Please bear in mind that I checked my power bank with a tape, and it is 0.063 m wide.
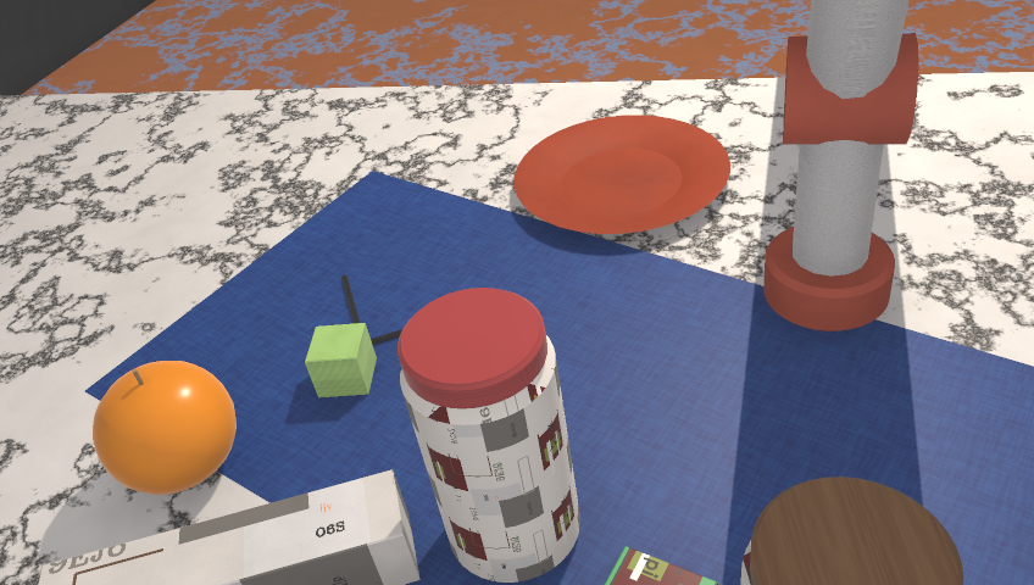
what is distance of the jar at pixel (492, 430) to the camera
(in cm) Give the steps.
Actual size ≈ 6.7 cm
Edges: (424, 456), (563, 413)
Apparent size = sqrt((563 - 424)^2 + (456 - 413)^2) = 145 px
Focal length ≈ 910 px
Depth = focal length * actual size / apparent size = 910 * 6.7 / 145 = 42.0 cm
